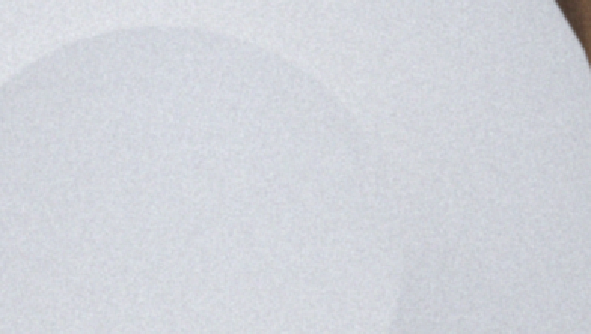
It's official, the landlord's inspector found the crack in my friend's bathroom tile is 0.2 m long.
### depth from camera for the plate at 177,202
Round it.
0.19 m

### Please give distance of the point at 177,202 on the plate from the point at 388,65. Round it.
0.07 m

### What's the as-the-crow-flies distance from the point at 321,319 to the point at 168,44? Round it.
0.09 m

